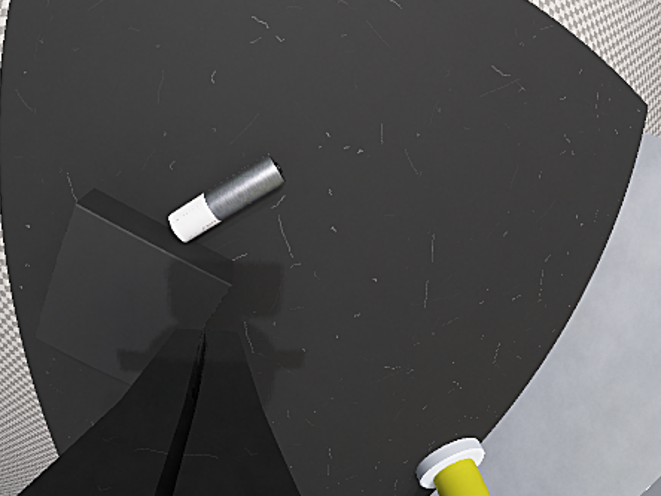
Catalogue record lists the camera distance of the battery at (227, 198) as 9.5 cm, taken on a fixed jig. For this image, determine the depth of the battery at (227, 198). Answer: 9.5 cm
